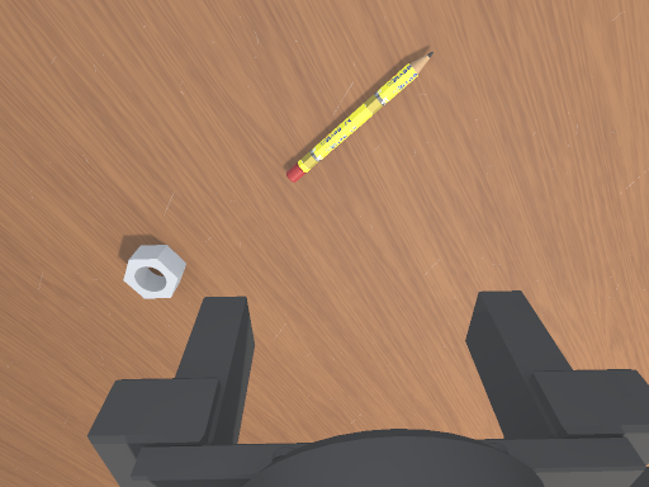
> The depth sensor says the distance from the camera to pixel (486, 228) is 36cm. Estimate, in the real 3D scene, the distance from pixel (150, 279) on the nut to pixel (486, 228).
33.3cm
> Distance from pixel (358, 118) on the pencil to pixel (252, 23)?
10.1cm
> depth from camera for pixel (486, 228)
36cm
